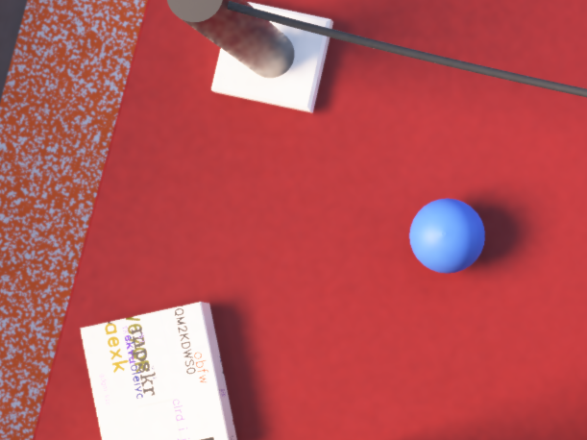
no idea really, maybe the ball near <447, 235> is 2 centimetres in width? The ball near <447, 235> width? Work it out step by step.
Depth ≈ 148.7 cm
Opposite edges: (421, 262), (473, 210)
Size in the image = √((473 − 421)² + (262 − 210)²) = 74 px
Focal length ≈ 2620 px
Physical size = depth × size in the image ÷ focal length = 148.7 × 74 ÷ 2620 = 4.2 cm
